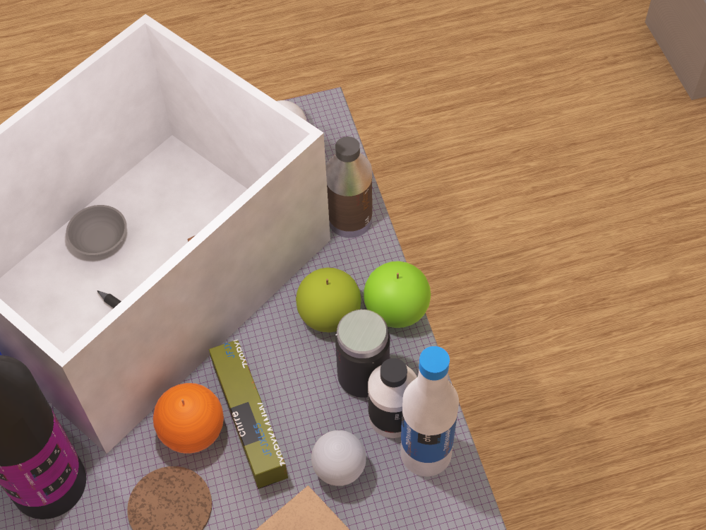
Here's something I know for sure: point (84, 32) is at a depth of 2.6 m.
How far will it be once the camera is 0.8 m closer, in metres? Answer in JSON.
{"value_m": 1.8}
